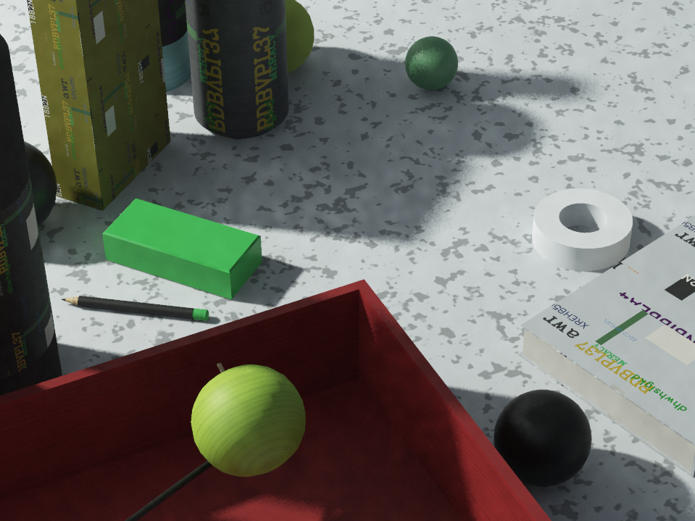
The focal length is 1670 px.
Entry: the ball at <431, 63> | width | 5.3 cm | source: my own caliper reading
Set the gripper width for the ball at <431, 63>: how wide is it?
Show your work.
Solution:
Physical size = 5.3 cm (from the question)
No estimate is needed, so the answer is 5.3 cm.
